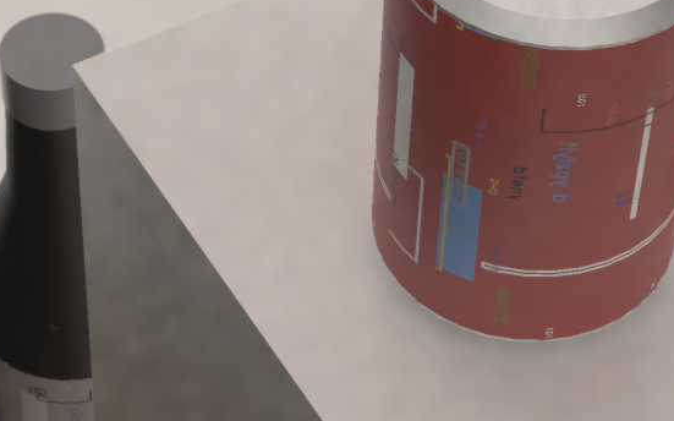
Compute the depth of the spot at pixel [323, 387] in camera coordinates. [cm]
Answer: 66.3 cm
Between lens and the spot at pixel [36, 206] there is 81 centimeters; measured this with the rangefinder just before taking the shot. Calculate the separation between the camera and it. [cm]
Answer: 81 cm
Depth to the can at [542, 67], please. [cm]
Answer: 58.2 cm
